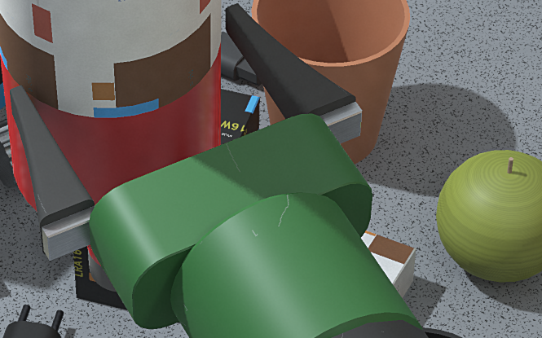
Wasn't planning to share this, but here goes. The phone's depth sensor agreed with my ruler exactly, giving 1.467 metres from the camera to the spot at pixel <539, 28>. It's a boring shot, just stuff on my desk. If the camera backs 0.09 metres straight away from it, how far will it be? 1.557 metres.
